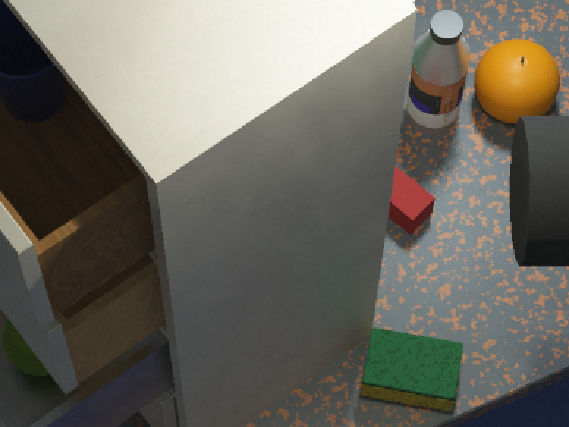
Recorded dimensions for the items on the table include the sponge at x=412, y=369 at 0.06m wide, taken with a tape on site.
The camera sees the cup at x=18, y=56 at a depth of 1.33m.
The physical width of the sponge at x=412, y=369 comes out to 0.06m.
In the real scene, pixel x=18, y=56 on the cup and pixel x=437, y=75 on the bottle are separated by 0.51m, point to point.
